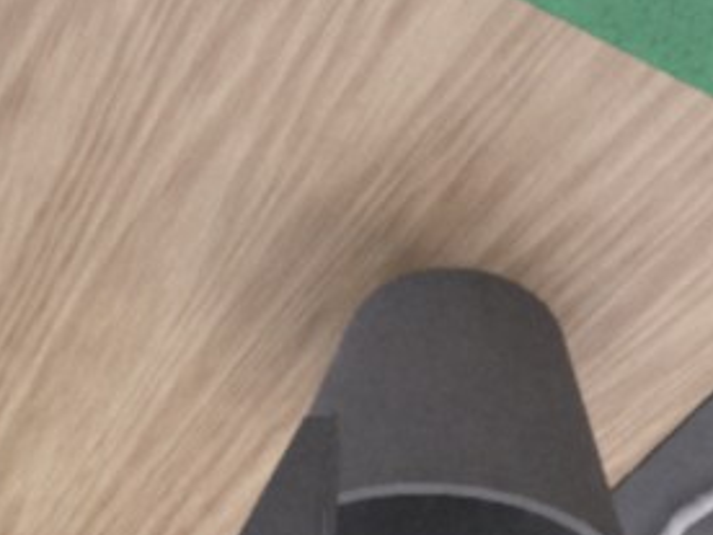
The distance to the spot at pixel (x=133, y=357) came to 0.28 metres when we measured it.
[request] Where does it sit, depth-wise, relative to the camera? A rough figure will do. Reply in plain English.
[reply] The spot at pixel (x=133, y=357) sits 0.28 metres from the camera.
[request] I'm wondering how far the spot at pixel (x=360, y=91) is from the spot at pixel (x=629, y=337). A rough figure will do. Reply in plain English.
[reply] The vector from the spot at pixel (x=629, y=337) to the spot at pixel (x=360, y=91) has a length of 0.1 metres.
